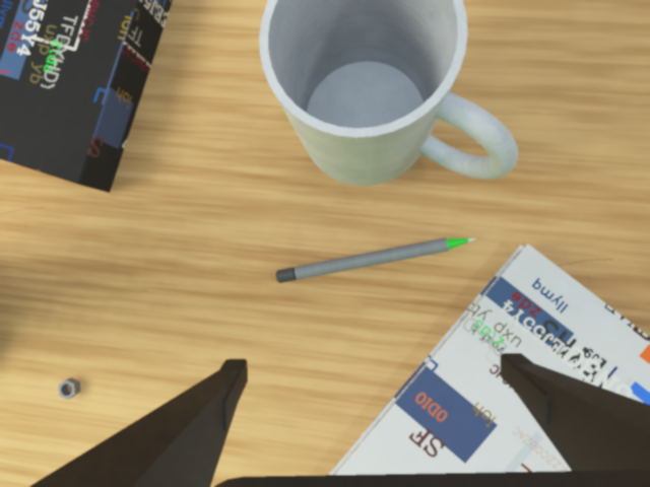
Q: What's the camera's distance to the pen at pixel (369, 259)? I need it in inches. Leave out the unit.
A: 8.6
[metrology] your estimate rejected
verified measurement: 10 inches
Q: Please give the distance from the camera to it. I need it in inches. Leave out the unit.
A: 10
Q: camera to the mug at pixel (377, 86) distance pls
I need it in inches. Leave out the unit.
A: 10.3
